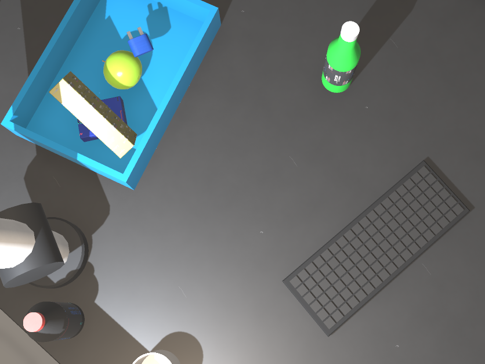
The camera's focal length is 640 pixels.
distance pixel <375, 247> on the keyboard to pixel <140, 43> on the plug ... 59cm.
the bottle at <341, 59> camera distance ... 114cm.
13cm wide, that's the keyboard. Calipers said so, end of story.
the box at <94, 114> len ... 17cm.
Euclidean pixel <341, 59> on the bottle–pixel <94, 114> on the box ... 45cm.
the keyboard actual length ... 36cm.
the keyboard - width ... 13cm.
